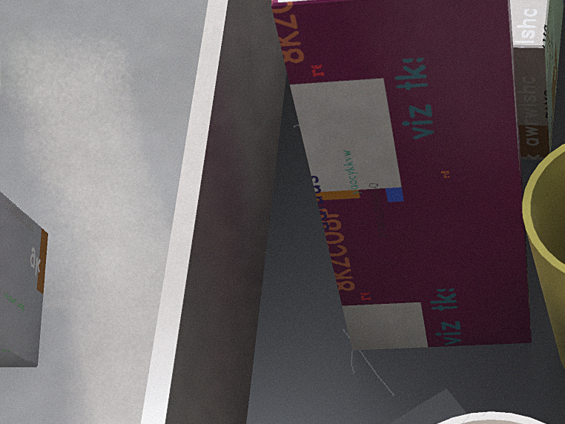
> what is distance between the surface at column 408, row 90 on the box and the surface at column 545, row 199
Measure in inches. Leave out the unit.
3.8
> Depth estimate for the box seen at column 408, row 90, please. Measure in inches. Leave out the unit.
21.8
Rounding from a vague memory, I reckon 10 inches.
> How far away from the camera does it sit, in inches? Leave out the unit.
21.8
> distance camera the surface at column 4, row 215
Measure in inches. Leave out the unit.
26.4
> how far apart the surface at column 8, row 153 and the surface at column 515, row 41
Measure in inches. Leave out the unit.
10.3
